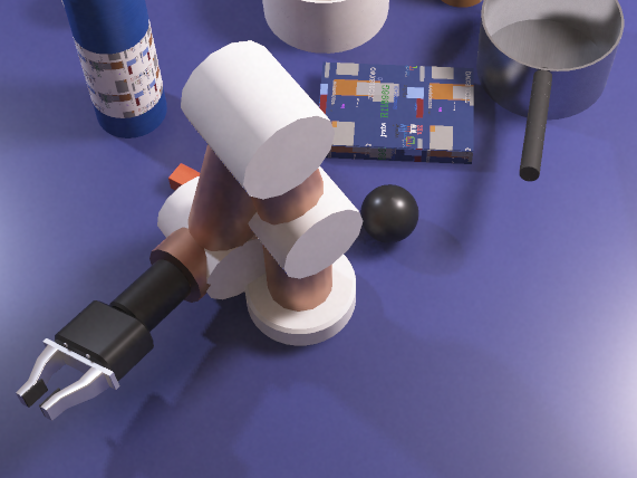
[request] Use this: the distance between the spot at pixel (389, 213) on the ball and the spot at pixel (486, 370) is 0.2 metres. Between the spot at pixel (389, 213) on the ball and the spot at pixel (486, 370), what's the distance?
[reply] Straight line: 0.2 metres.
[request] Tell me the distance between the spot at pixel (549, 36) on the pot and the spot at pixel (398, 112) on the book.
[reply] I get 0.24 metres.
